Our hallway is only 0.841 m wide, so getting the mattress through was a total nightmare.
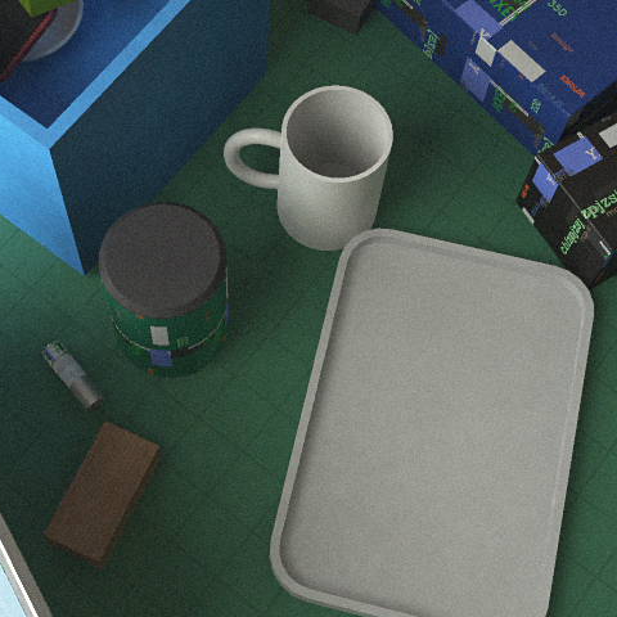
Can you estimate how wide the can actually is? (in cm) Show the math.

Distance ≈ 71.9 cm
Edge pixels: (105, 291), (227, 288)
Span in the image = √((227 - 105)² + (291 - 288)²) = 122 px
Focal length ≈ 1250 px
Actual span = distance × span in the image / focal length = 71.9 × 122 / 1250 = 7.0 cm
